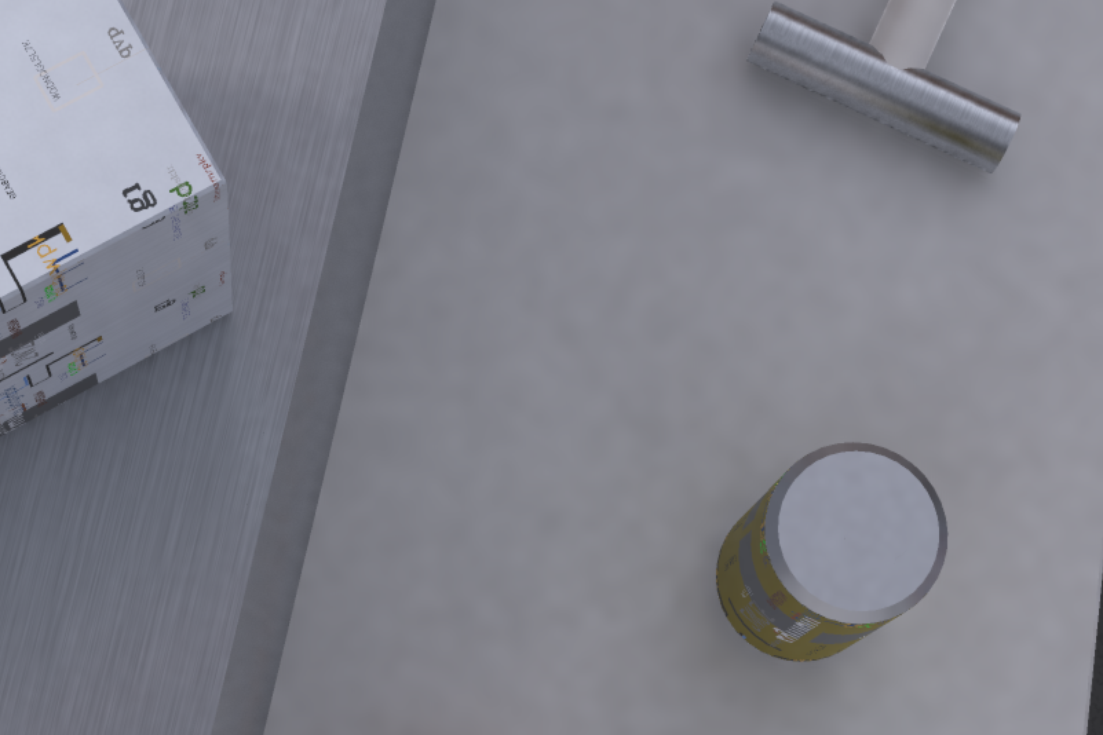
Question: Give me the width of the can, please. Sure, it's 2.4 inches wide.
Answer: 2.4 inches.

